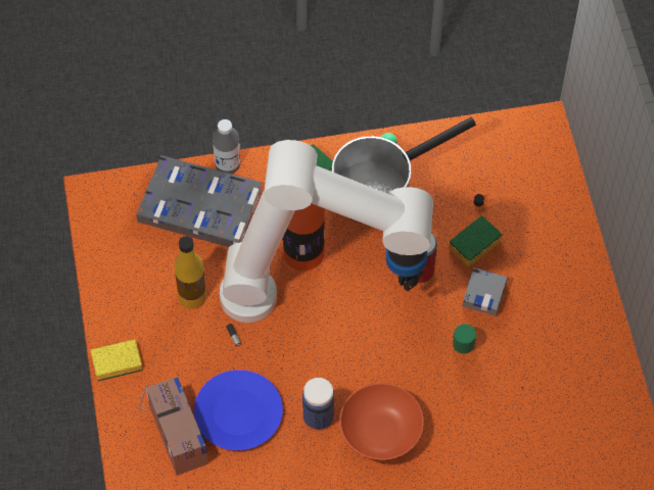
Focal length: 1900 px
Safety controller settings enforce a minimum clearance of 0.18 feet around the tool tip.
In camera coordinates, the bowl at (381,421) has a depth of 12.8 feet.
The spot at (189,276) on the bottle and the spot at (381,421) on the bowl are 1.6 feet apart.
